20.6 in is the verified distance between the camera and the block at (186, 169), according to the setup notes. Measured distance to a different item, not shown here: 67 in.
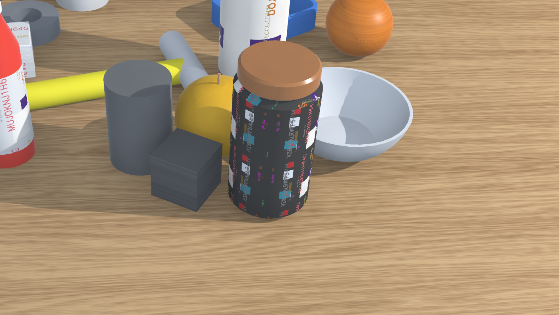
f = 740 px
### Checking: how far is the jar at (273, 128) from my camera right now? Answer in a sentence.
The z-distance from the camera to the jar at (273, 128) is 19.2 in.

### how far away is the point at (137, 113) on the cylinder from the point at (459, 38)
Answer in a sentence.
The direct distance between the point at (137, 113) on the cylinder and the point at (459, 38) works out to 15.4 in.

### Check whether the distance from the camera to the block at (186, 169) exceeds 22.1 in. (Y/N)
N

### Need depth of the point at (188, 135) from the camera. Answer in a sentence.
The camera is separated from the point at (188, 135) by 21.8 in.

